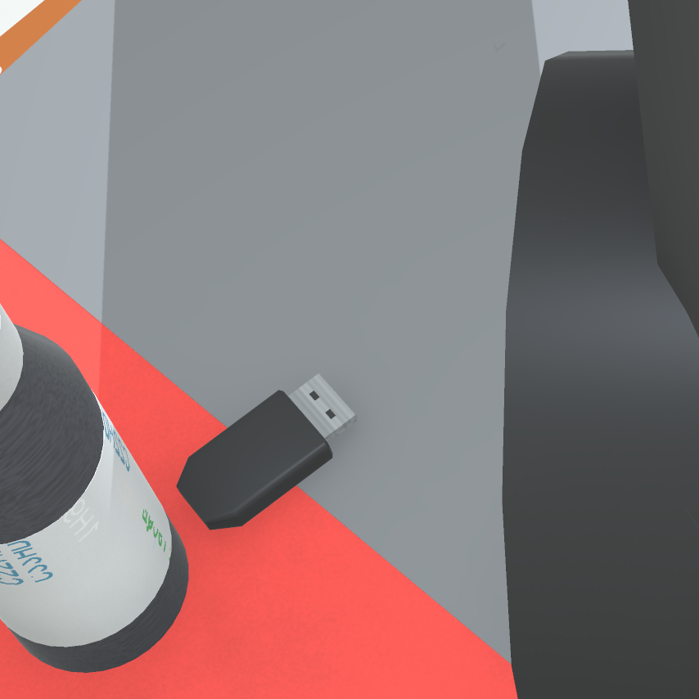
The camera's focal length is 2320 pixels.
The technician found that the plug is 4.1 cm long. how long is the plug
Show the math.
Real span ≈ 4.1 cm (given)
No estimate is needed, so the answer is 4.1 cm.
